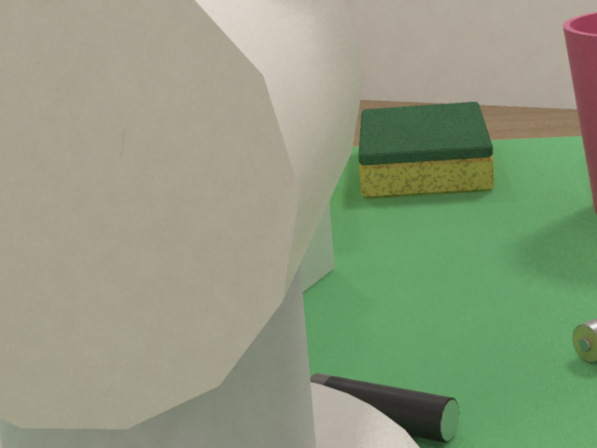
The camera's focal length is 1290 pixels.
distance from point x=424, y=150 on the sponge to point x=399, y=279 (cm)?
12.3
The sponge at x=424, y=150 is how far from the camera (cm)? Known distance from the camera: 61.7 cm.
61.7
